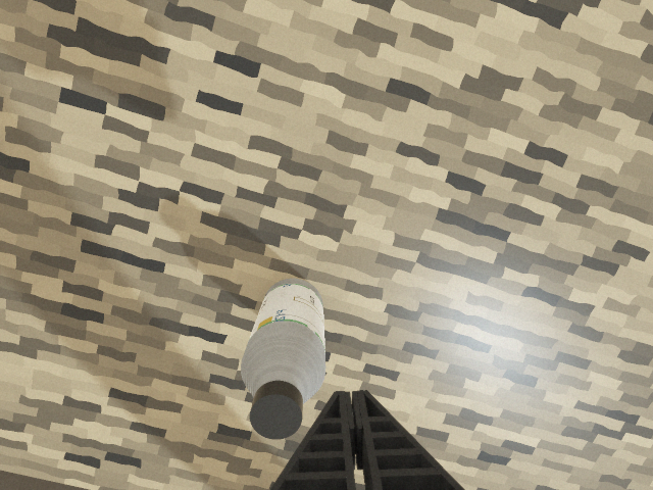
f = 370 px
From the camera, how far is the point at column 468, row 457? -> 40.8 centimeters
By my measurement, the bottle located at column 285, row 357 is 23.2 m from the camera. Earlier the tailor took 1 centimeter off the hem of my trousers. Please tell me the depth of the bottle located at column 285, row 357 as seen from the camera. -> 23.2 m can't be right. It looks like about 23.2 centimeters.
